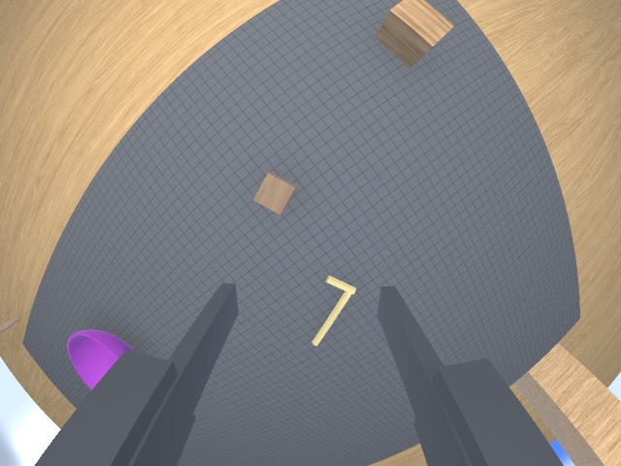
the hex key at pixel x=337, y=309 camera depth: 24.7 cm
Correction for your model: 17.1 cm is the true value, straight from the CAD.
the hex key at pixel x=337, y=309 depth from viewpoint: 17.1 cm
